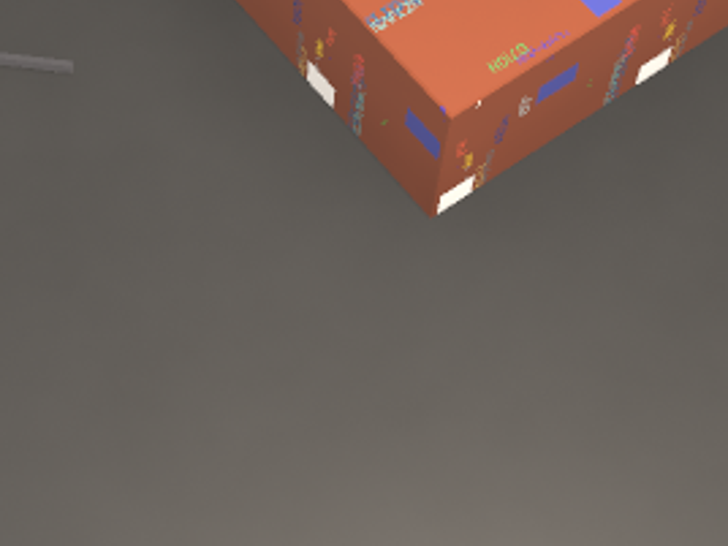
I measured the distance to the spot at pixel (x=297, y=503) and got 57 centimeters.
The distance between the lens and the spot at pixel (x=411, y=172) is 60 centimeters.
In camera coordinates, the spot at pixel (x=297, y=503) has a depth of 57 centimeters.
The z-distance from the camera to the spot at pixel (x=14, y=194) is 60 centimeters.
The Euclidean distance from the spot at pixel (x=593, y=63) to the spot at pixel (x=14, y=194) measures 15 centimeters.
